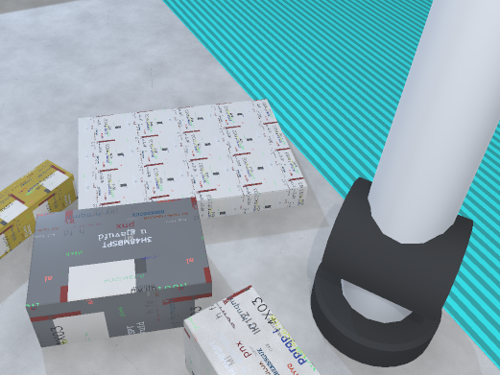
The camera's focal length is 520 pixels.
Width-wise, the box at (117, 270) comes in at 14.9 cm.
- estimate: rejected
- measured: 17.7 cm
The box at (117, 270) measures 17.7 cm across.
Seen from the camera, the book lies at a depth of 71.8 cm.
